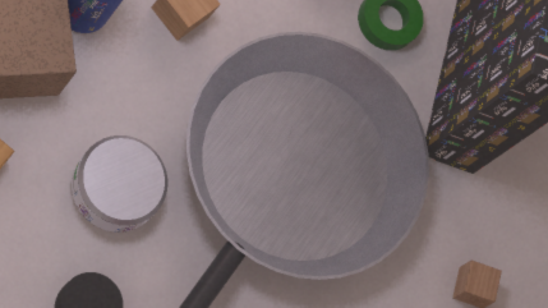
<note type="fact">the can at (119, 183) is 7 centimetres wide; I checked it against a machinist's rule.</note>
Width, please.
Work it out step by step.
Real size = 7.0 cm (from the question)
Answer: 7.0 cm
